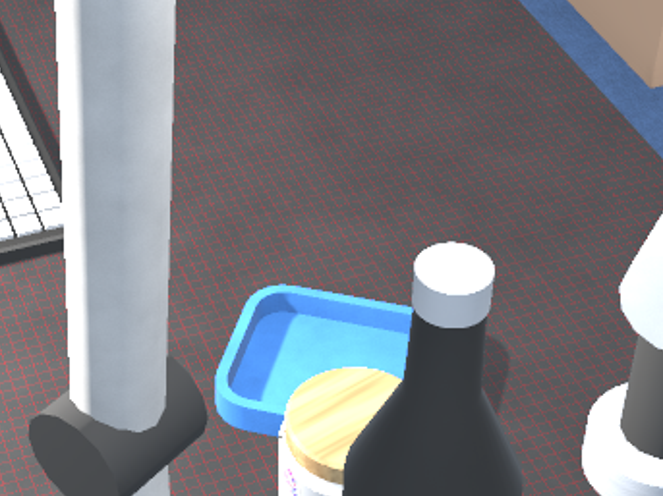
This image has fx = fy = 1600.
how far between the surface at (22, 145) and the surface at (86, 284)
50.6 cm

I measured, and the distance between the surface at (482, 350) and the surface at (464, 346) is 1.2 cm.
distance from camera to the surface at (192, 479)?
84.1 cm

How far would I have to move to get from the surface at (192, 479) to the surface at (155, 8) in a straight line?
38.3 cm

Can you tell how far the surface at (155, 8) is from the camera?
51.4 cm

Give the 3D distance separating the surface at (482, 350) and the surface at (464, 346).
1.2 cm

